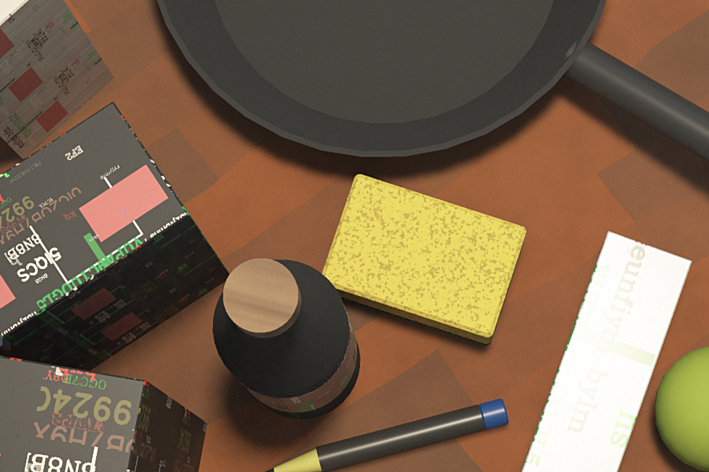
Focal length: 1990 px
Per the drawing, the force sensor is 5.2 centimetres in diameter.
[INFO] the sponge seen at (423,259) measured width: 6.2 centimetres
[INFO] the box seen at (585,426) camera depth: 97.5 centimetres
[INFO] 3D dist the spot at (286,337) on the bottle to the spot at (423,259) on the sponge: 18 centimetres
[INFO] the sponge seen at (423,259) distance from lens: 99 centimetres
